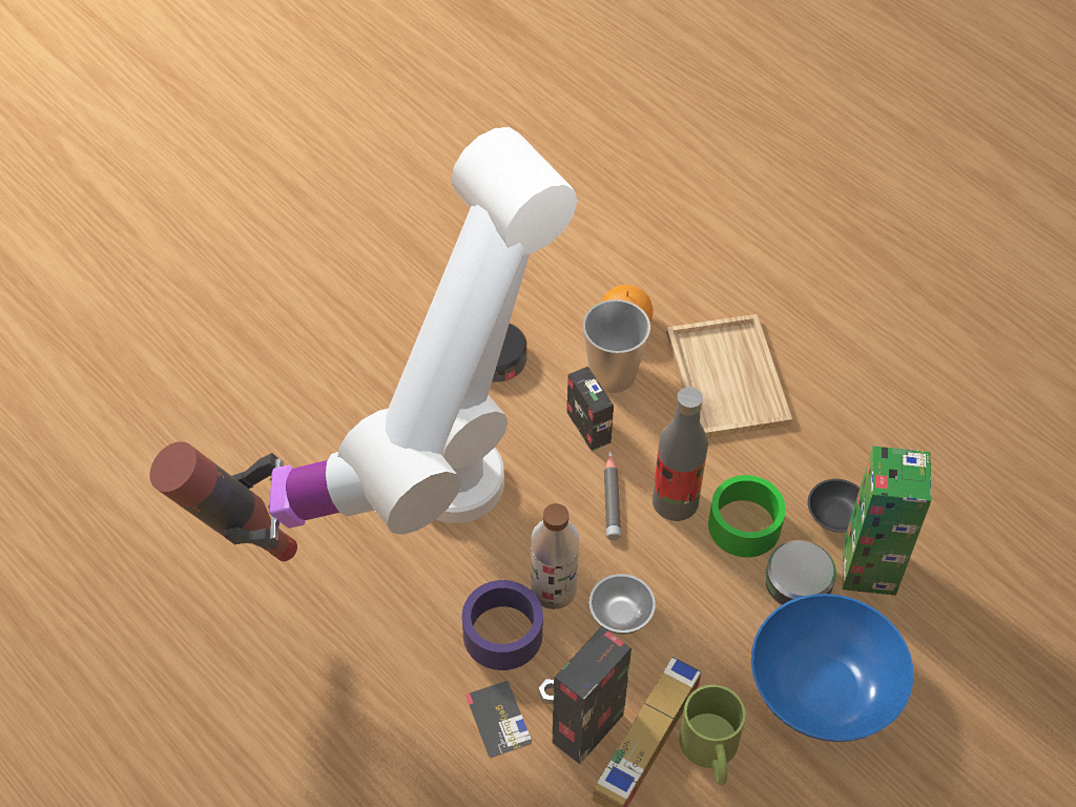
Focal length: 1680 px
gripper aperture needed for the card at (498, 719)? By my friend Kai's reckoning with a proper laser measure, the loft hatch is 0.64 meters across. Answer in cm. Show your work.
Distance from the camera ≈ 198.9 cm
Opposite edges: (477, 726), (519, 710)
Size in pixels = √((519 - 477)² + (726 - 710)²) = 45 px
Actual size = distance from the camera · size in pixels / focal length = 198.9 · 45 / 1680 = 5.3 cm
